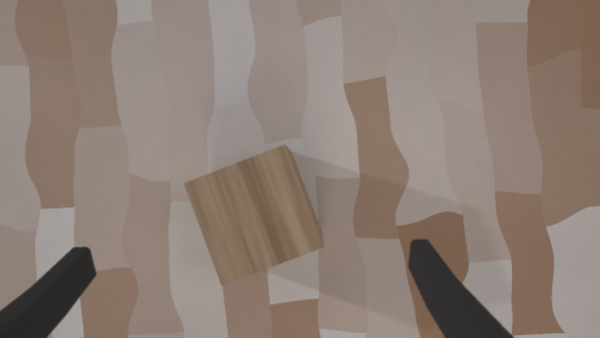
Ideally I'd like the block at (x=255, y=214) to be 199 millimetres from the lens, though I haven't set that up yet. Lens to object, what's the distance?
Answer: Around 154 millimetres.
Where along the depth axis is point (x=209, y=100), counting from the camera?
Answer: Somewhere near 199 millimetres.
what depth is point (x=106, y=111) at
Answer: It's 201 millimetres away.
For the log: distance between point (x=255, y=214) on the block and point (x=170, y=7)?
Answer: They're about 120 millimetres apart.
